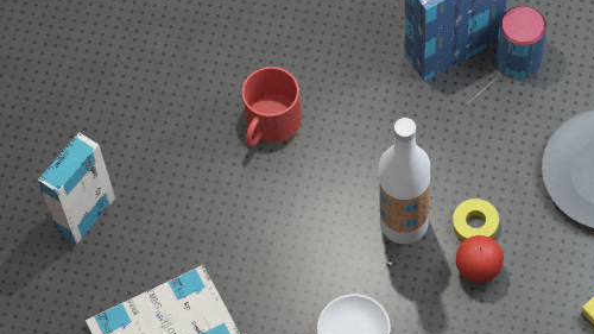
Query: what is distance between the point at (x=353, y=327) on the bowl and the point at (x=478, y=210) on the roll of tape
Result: roughly 0.27 metres
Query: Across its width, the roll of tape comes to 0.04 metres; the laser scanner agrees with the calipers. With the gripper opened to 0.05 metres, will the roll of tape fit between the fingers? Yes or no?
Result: yes
